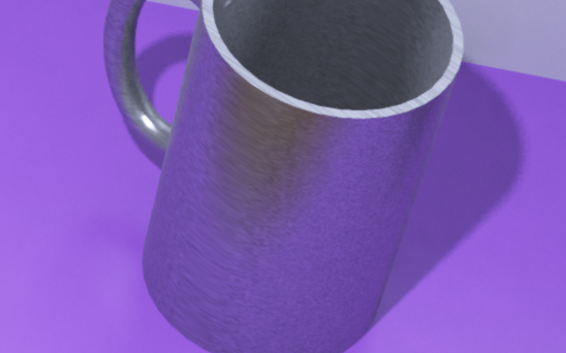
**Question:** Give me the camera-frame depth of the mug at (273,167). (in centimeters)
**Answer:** Approximately 77 centimetres.

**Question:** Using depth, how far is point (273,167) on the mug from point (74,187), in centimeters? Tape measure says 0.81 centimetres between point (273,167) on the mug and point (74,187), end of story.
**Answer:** About 12 centimetres, going by the photo. Is 0.81 centimetres a typo?

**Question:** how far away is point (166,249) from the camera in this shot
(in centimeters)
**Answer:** Point (166,249) sits about 82 centimetres away.

